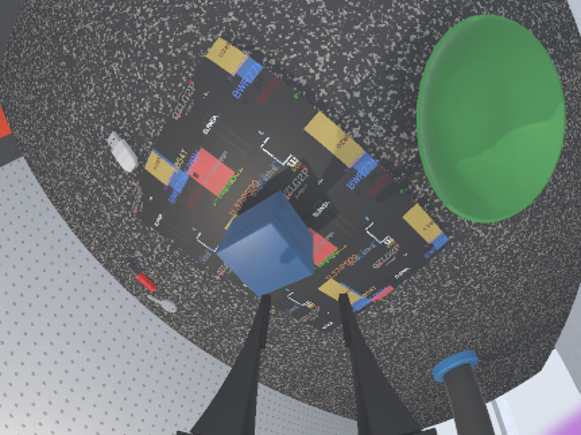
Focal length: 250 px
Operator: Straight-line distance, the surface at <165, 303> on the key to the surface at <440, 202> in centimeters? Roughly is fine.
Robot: ~33 cm.
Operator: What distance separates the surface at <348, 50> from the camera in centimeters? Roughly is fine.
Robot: ~14 cm.
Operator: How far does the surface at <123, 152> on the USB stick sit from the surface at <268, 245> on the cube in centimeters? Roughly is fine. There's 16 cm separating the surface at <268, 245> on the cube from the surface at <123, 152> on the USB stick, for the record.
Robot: 16 cm.
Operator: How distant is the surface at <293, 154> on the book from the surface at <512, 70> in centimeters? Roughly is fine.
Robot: ~20 cm.
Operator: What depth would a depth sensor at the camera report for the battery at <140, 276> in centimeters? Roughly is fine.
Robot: ~26 cm.
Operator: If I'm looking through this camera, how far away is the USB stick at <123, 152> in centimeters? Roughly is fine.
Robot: ~18 cm.
